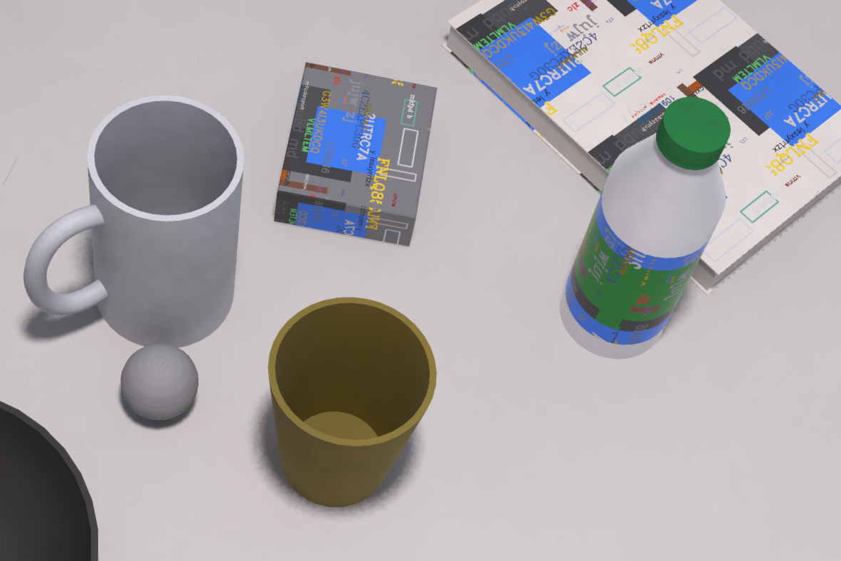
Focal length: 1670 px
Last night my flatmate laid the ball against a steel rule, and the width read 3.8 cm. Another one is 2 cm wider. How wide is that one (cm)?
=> 5.8 cm
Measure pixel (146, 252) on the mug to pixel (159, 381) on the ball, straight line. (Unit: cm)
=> 7 cm
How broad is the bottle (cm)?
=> 5.9 cm
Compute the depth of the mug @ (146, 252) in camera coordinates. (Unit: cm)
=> 80.5 cm
